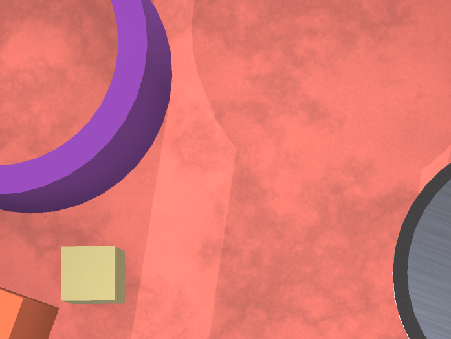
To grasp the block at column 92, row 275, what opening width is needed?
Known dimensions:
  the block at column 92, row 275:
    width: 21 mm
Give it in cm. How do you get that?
Actual span ≈ 2.1 cm, as given
So the width is 2.1 cm.
